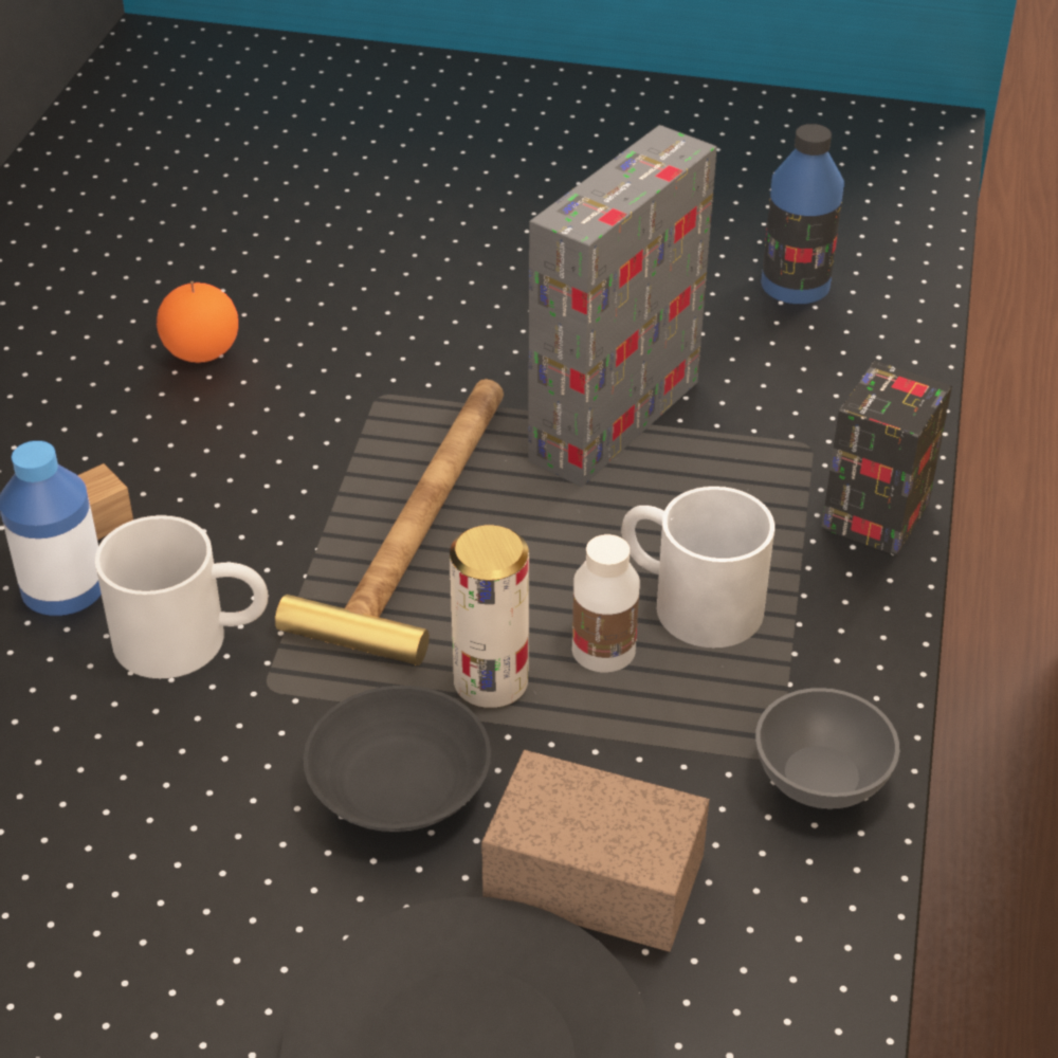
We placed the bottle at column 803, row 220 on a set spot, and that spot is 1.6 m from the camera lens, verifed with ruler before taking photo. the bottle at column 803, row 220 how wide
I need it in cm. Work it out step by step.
Depth = 160.0 cm (from the question)
Endpoints: (769, 209), (838, 218)
Apparent size = √((838 − 769)² + (218 − 209)²) = 70 px
Focal length ≈ 1880 px
True size = depth × apparent size / focal length = 160.0 × 70 / 1880 = 6.0 cm
